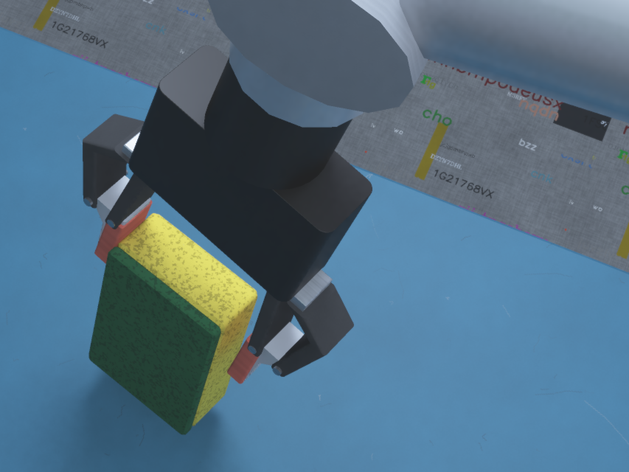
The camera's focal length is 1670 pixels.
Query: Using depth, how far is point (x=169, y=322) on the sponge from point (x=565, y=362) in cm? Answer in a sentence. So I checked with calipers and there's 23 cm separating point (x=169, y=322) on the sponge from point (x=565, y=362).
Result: No need to estimate: it's 23 cm.
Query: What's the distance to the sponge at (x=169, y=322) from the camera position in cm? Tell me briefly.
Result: 78.2 cm from the camera.
